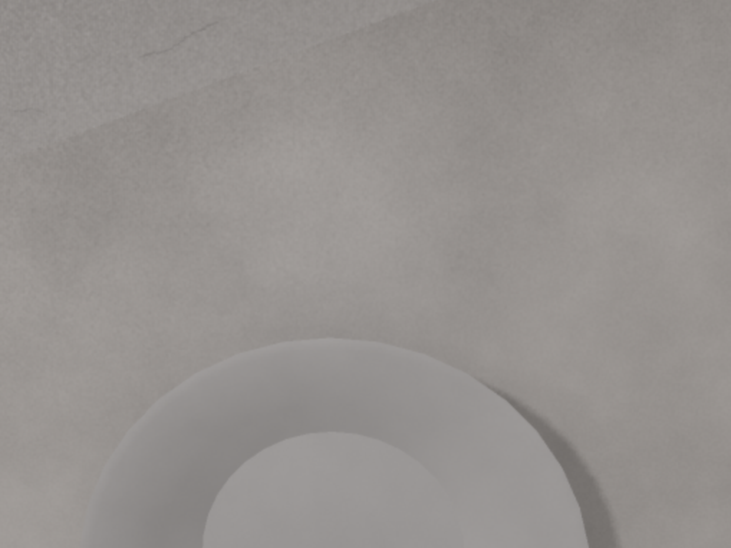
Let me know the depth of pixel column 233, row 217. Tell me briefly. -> Approximately 170mm.
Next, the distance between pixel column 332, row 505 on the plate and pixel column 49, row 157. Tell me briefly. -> Somewhere around 130mm.
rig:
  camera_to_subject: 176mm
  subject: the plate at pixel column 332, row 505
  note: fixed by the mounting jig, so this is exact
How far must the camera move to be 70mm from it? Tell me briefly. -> That would be 106mm.
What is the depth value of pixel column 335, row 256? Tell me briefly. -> 171mm.
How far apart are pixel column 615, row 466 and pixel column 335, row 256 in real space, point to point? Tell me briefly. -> Straight line: 104mm.
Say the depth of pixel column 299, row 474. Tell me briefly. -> Depth: 174mm.
